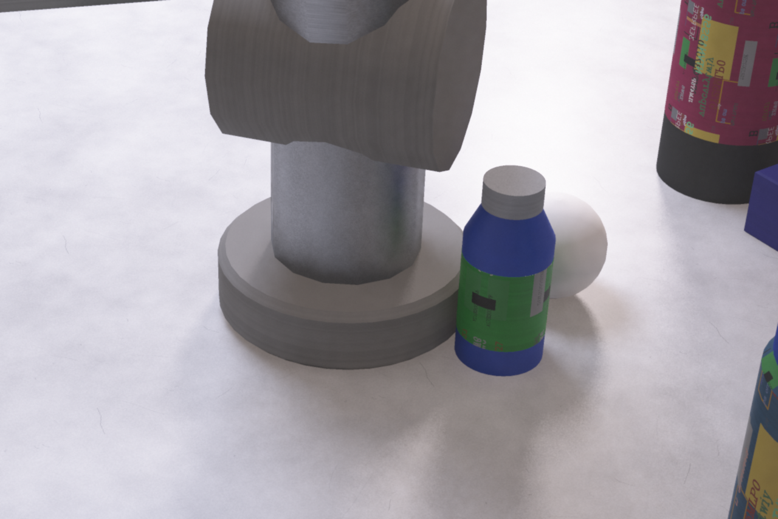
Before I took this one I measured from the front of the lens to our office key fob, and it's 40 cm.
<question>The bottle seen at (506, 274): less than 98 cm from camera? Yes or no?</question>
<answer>Yes</answer>
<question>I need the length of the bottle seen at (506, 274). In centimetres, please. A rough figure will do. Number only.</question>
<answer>11</answer>
